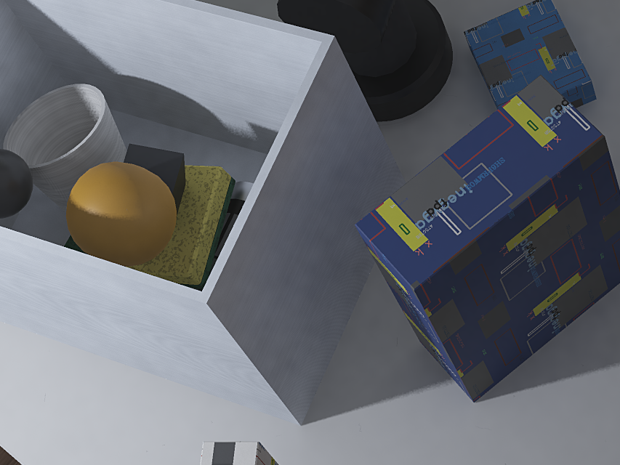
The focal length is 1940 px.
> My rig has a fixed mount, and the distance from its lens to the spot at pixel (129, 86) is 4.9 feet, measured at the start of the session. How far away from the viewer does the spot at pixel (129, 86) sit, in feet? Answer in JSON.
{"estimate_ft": 4.9}
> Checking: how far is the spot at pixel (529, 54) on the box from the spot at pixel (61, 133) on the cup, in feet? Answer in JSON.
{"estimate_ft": 1.2}
